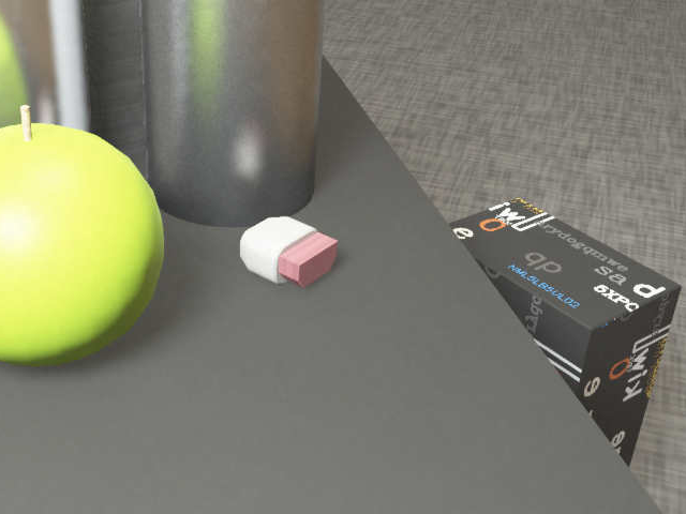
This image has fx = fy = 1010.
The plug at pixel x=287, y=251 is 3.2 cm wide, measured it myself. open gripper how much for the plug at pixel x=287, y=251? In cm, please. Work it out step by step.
Actual span = 3.2 cm (as stated)
There's nothing to calculate: the width is 3.2 cm.
